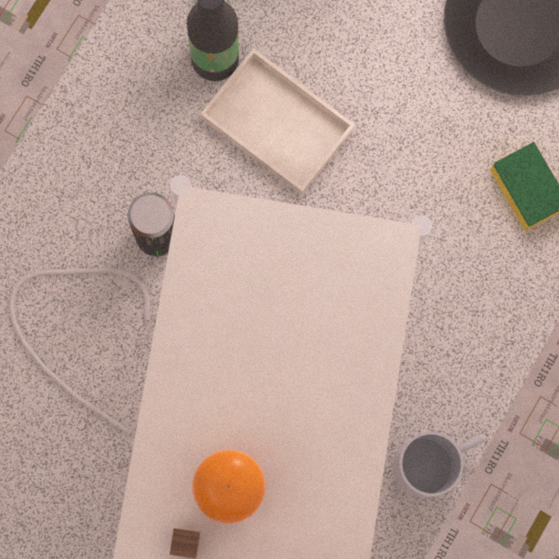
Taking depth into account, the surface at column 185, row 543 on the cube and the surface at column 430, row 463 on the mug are 0.61 m apart.
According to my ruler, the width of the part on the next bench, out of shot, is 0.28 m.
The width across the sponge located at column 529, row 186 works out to 0.06 m.
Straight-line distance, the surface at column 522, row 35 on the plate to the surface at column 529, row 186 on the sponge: 0.2 m.
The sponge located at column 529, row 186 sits 1.91 m from the camera.
